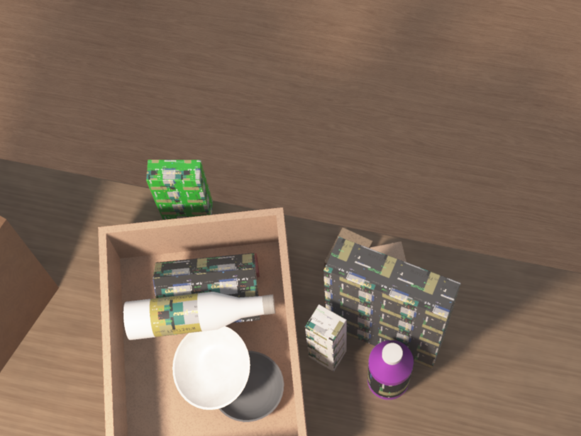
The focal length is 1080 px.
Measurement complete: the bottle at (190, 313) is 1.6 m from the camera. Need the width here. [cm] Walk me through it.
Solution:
Distance from the camera: about 160.0 cm (from the question)
Opposite edges: (197, 294), (201, 331)
Size in the image = sqrt((201 - 197)^2 + (331 - 294)^2) = 37 px
True size = distance from the camera * size in the image / focal length = 160.0 * 37 / 1080 = 5.5 cm
